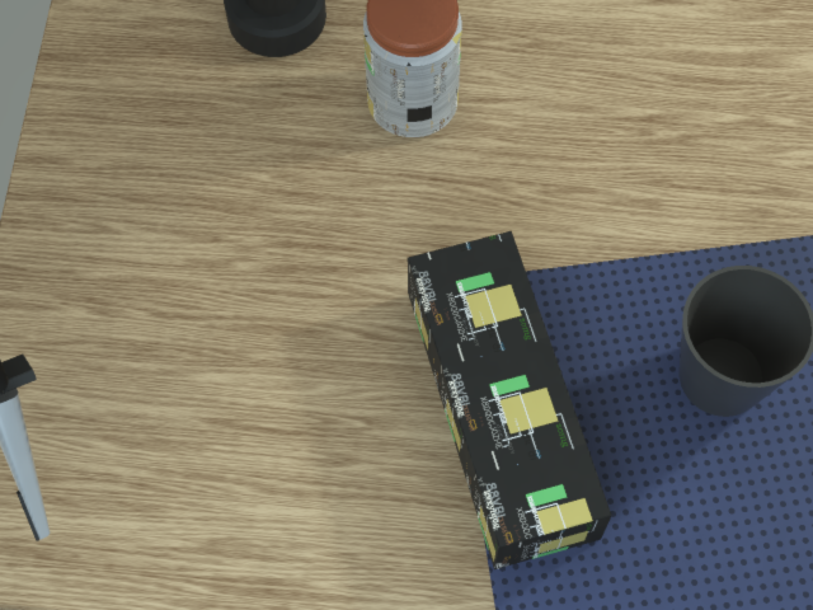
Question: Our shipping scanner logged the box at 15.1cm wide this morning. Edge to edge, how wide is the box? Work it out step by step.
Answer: Physical size = 15.1 cm, as given
So the width is 15.1 cm.
